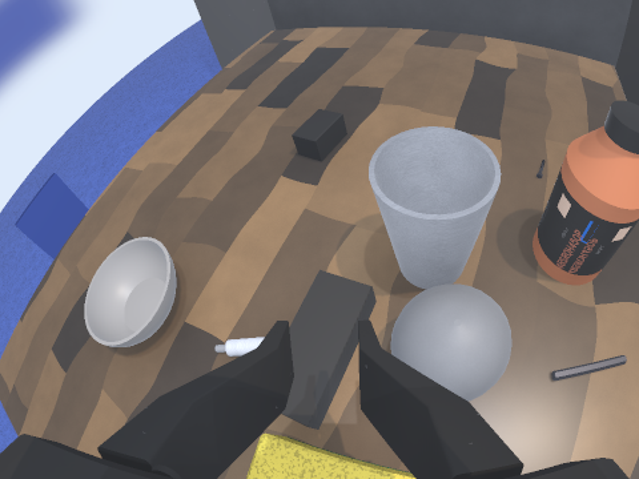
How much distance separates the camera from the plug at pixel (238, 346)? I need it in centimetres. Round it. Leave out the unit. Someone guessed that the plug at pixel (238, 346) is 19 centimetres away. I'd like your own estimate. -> 23
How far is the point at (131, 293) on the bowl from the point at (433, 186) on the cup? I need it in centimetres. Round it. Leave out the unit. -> 28
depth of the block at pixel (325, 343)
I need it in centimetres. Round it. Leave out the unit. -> 20
